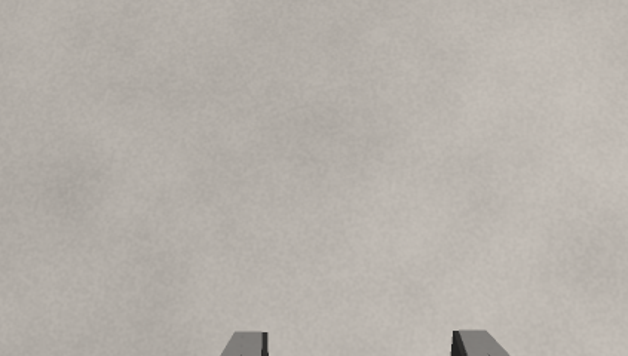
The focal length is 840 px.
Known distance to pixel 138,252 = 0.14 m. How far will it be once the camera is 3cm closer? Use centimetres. 11cm
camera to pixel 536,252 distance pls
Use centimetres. 14cm
